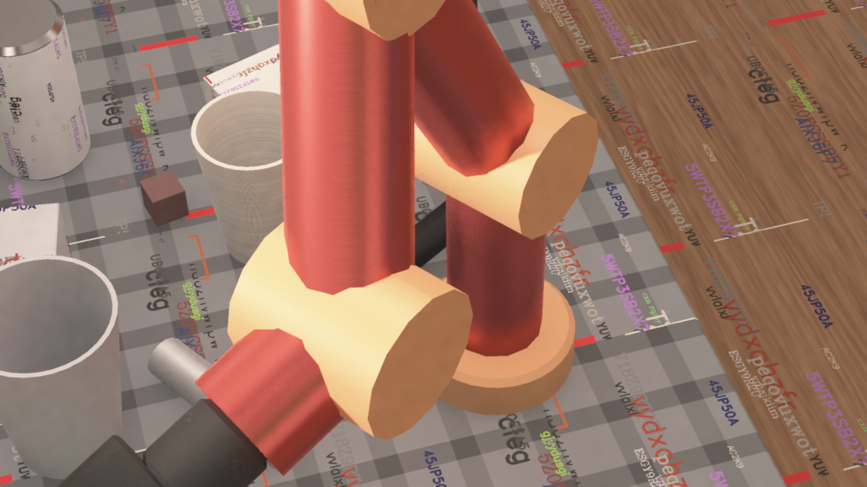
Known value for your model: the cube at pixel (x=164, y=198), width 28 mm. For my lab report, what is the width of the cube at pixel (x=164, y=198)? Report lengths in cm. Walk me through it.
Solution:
True size = 2.8 cm (as stated)
Answer: 2.8 cm
